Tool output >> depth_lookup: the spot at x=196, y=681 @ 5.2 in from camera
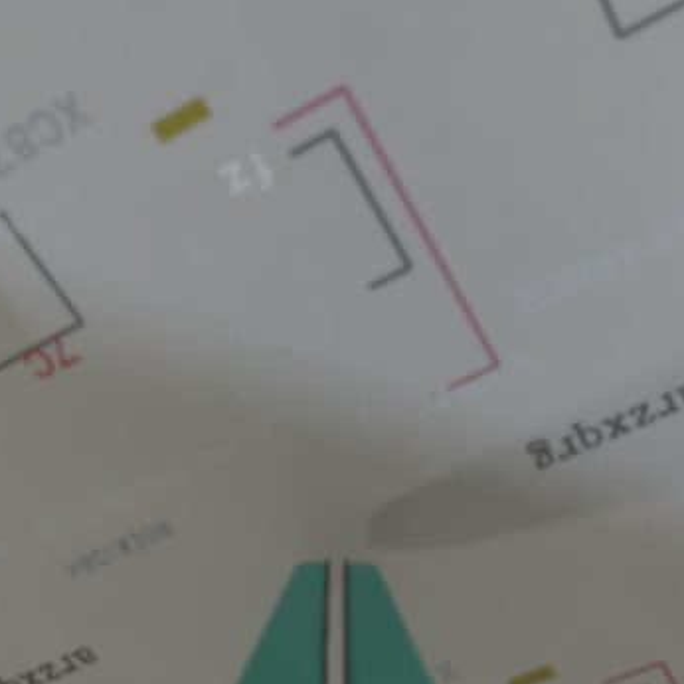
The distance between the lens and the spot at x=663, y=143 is 3.8 in.
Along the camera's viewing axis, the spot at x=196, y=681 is 5.2 in out.
